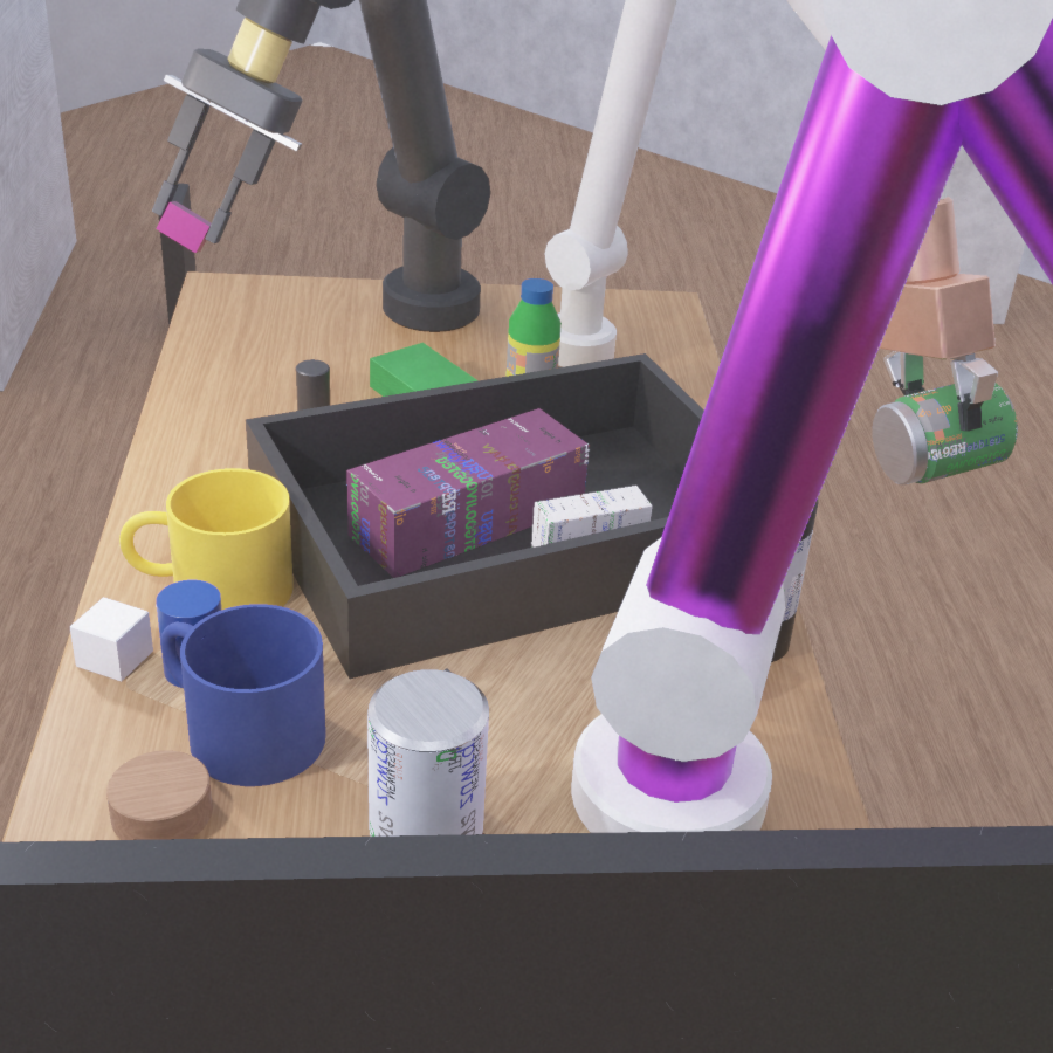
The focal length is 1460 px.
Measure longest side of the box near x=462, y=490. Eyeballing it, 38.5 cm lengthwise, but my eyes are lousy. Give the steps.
Distance from the camera ≈ 121.9 cm
Opposite edges: (349, 531), (587, 454)
Size in the image = √((587 - 349)² + (531 - 454)²) = 250 px
True size = distance from the camera × size in the image / focal length = 121.9 × 250 / 1460 = 20.9 cm
